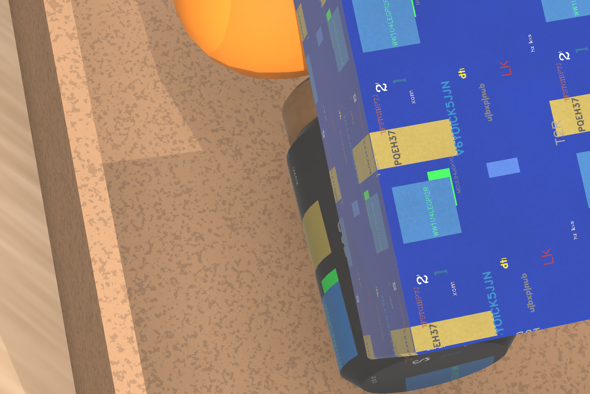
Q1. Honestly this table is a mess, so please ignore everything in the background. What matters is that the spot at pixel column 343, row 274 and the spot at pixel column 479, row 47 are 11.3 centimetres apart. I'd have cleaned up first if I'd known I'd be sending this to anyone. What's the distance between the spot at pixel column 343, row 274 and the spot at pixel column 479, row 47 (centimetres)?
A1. 11.3 centimetres

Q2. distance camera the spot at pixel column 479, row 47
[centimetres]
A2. Depth: 36.5 centimetres.

